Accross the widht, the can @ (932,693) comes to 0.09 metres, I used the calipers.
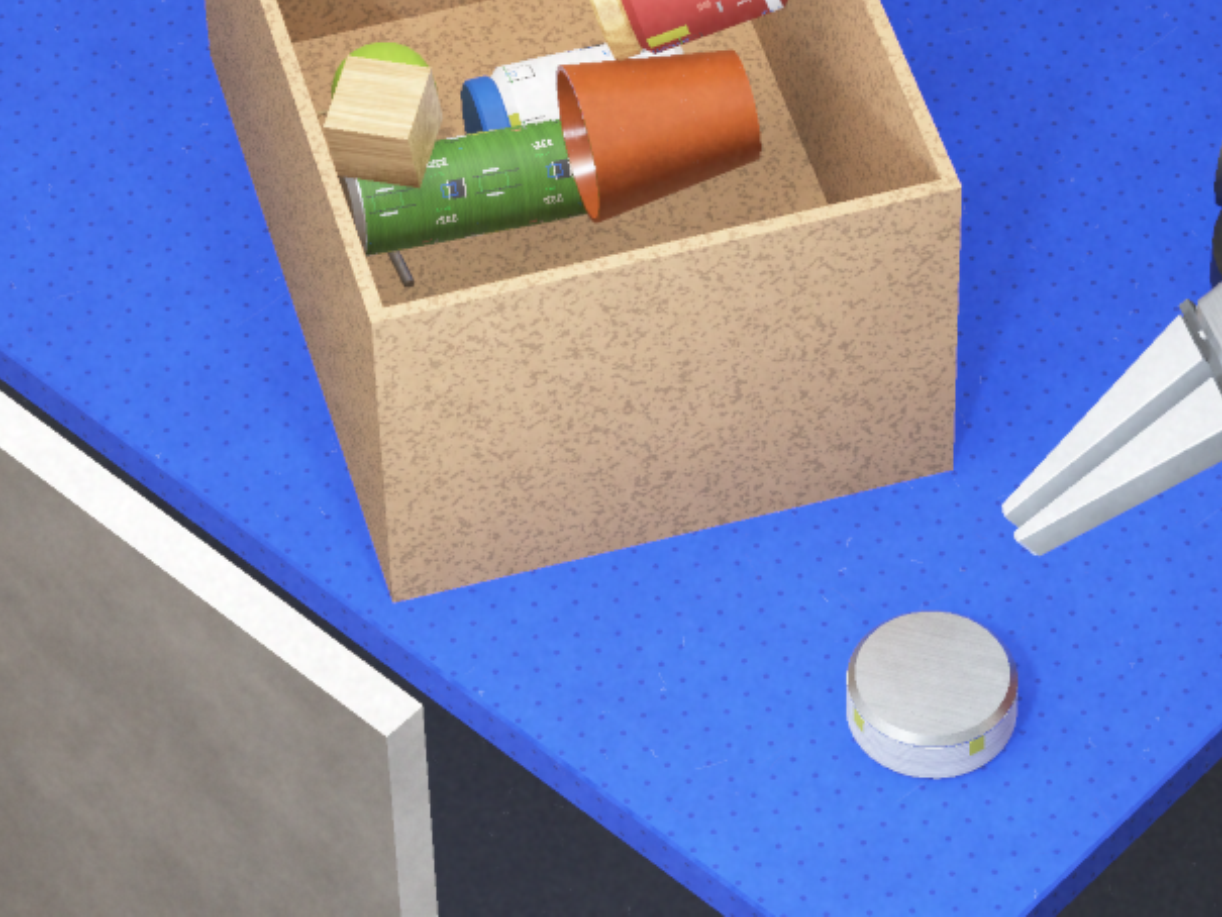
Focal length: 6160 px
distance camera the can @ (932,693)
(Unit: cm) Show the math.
Actual span ≈ 9.0 cm (as stated)
Endpoints: (847, 694), (1016, 694)
Apparent span = 1016 − 847 = 169 px
Distance from the camera = focal length × actual span / apparent span = 6160 × 9.0 / 169 = 328.0 cm
